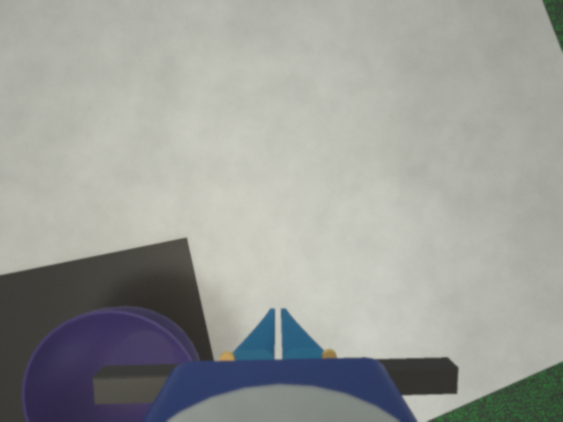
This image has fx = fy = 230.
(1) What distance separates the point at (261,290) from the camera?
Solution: 312 mm
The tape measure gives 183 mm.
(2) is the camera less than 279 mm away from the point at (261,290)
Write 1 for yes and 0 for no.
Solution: 1
